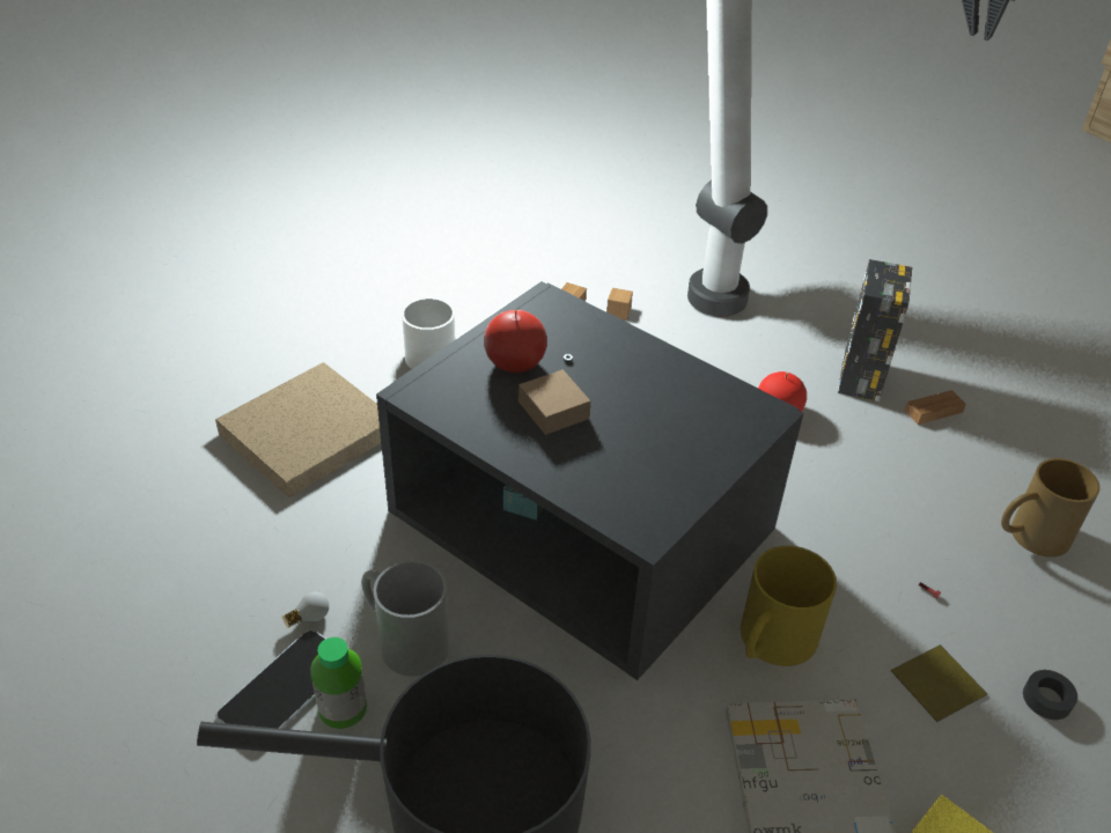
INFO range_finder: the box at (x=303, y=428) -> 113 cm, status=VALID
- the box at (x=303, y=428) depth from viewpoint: 113 cm
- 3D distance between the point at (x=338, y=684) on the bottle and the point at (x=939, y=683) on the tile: 51 cm
